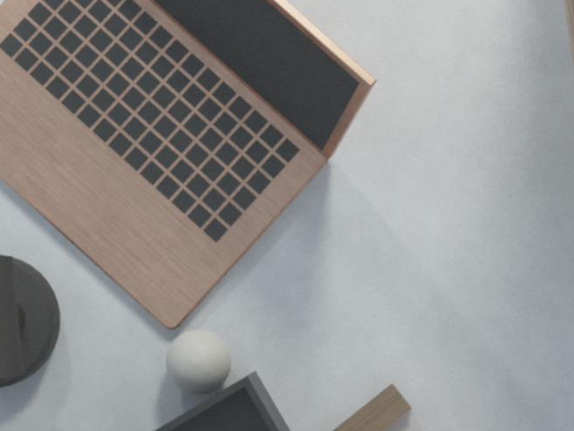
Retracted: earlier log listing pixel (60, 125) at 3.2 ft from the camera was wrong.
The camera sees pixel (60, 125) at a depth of 4.4 ft.
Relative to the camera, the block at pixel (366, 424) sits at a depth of 4.3 ft.
